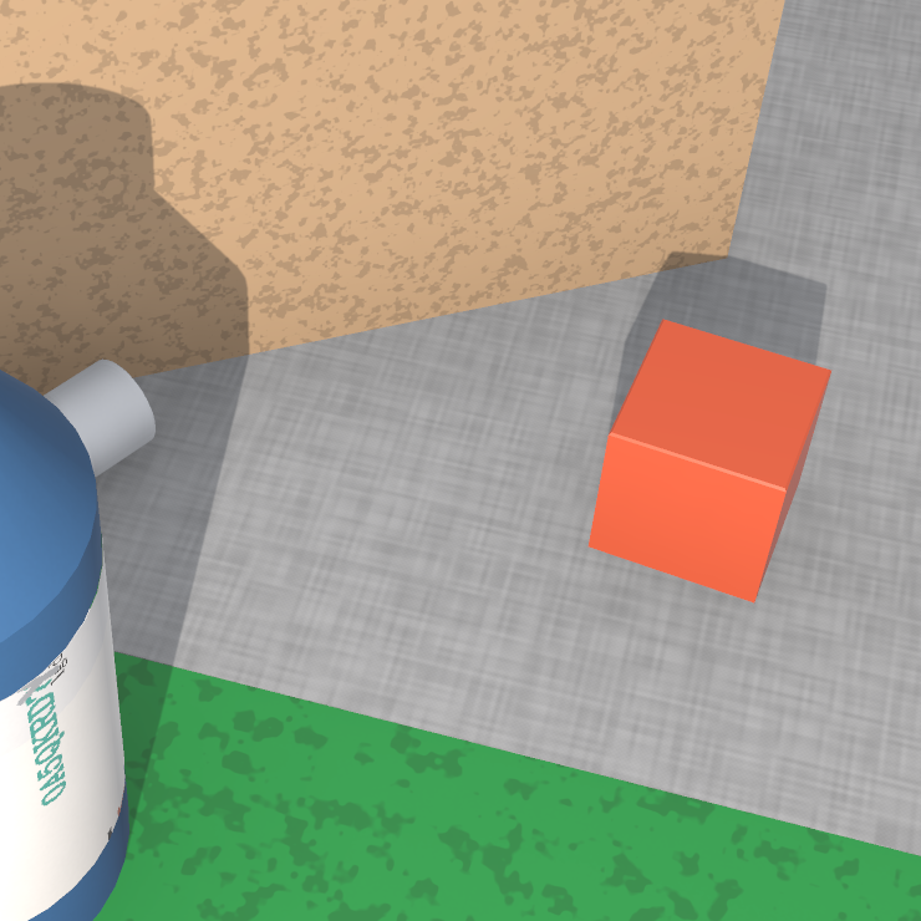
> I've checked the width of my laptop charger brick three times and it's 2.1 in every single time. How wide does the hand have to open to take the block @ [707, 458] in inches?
1.3 in
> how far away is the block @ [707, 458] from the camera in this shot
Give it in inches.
13.7 in
